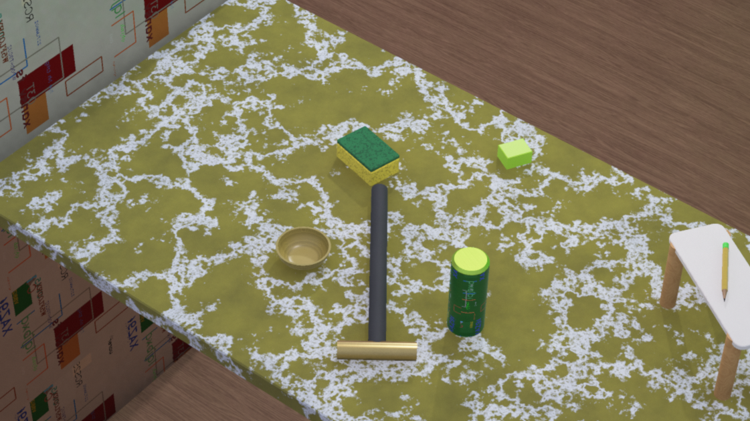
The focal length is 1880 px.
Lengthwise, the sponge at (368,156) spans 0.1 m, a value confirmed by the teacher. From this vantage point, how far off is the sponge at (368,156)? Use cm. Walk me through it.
Real size = 10.0 cm (as stated)
Edge pixels: (345, 135), (390, 175)
Size in the image = sqrt((390 - 345)^2 + (175 - 135)^2) = 60 px
Depth = focal length * real size / size in the image = 1880 * 10.0 / 60 = 313.3 cm
